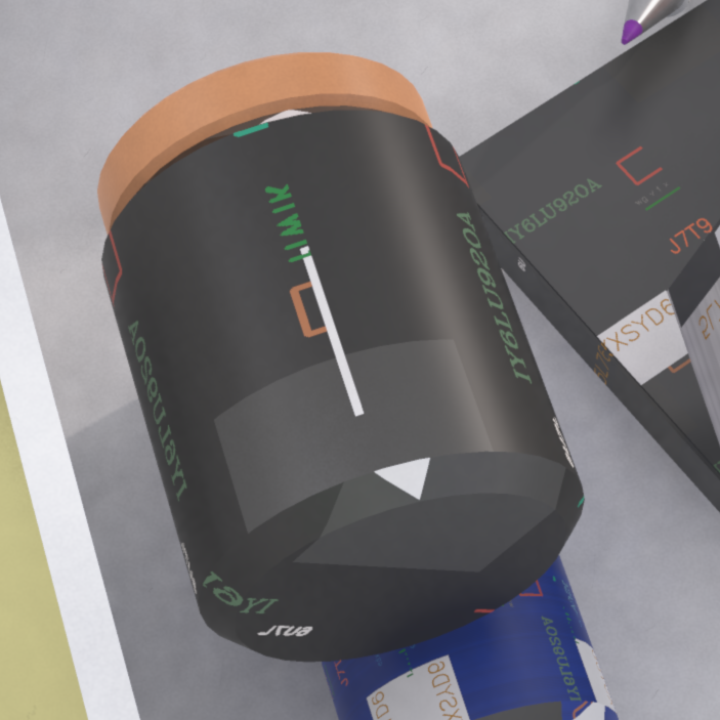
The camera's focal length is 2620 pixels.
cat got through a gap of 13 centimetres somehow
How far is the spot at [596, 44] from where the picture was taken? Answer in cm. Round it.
Approx. 73 centimetres
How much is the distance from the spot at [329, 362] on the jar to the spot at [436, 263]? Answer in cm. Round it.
Approx. 4 centimetres
